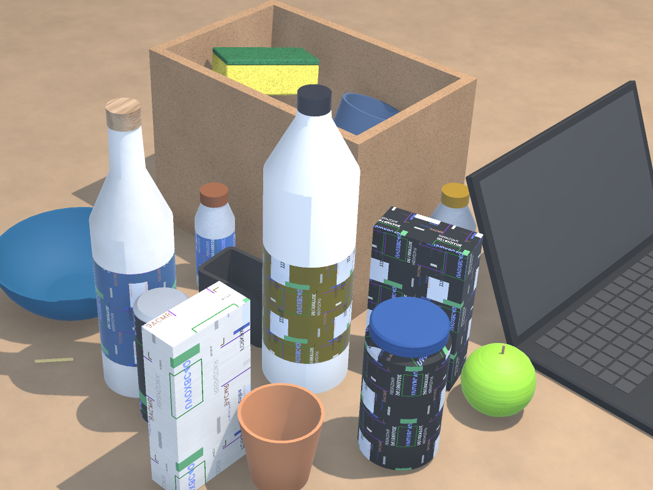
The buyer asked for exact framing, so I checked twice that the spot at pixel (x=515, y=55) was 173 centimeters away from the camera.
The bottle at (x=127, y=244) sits 98 centimeters from the camera.
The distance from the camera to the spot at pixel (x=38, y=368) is 111 centimeters.
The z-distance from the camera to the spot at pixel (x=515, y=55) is 173 centimeters.
